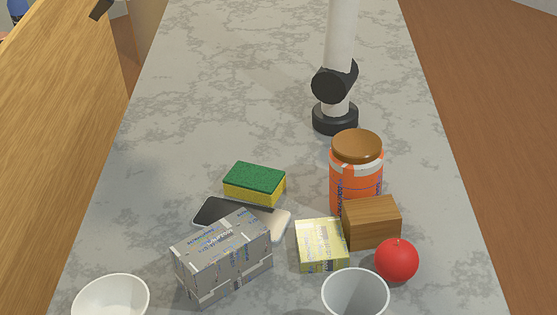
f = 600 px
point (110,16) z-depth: 382.8 centimetres.
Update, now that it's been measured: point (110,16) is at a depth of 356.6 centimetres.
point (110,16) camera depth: 356.6 centimetres.
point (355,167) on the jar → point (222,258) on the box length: 22.1 centimetres.
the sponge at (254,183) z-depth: 92.1 centimetres.
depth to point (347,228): 82.8 centimetres.
